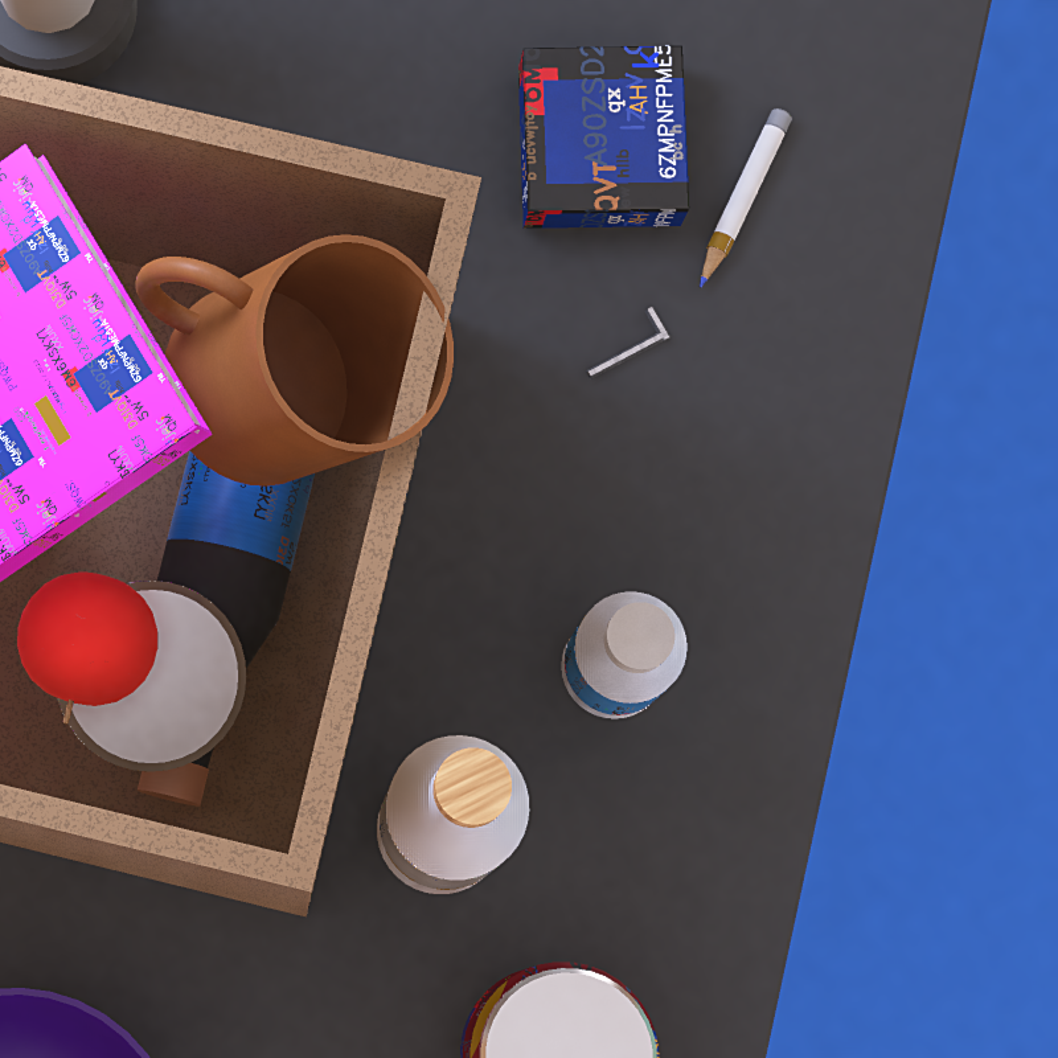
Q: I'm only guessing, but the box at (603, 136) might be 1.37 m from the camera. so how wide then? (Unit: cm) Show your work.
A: Distance from the camera ≈ 133.9 cm
Opposite edges: (521, 138), (685, 135)
Span in pixels = sqrt((685 - 521)^2 + (138 - 135)^2) = 164 px
Focal length ≈ 2770 px
True span = distance from the camera * span in pixels / focal length = 133.9 * 164 / 2770 = 7.9 cm
